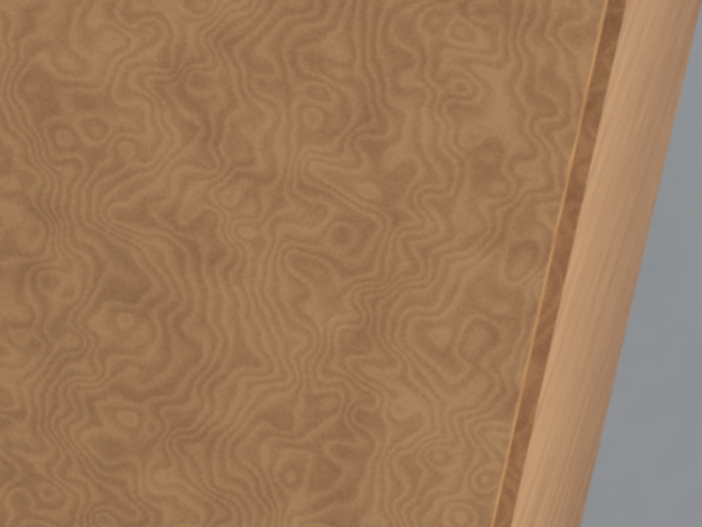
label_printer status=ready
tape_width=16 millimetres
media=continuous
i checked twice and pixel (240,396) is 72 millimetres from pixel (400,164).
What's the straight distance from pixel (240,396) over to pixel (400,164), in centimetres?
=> 7.2 centimetres.
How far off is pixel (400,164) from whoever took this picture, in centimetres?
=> 112.6 centimetres.
